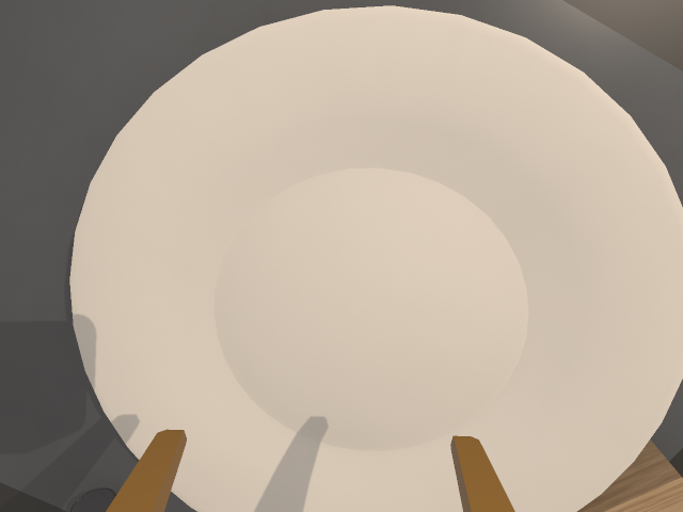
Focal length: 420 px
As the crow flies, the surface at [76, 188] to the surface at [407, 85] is 5.4 in.
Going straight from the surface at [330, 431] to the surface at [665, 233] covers 6.1 in.
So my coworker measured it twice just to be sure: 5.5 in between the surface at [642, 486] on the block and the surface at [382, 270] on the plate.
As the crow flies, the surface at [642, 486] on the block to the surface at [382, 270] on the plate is 5.5 in.
